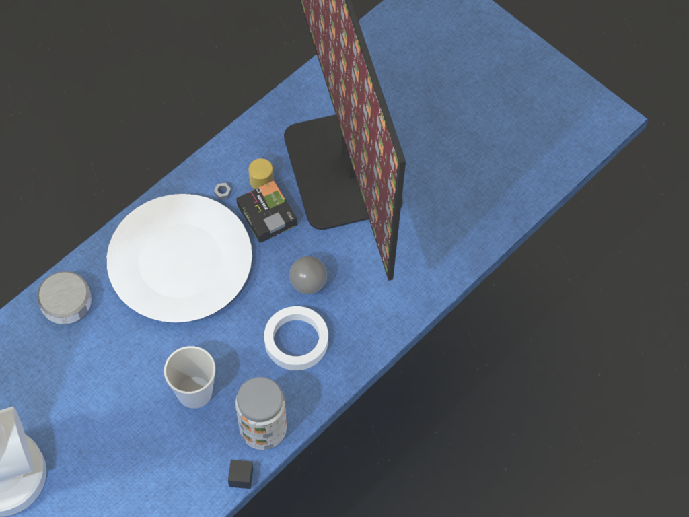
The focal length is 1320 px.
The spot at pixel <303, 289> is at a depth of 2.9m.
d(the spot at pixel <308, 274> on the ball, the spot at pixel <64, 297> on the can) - 0.5m
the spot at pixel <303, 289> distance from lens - 2.9m
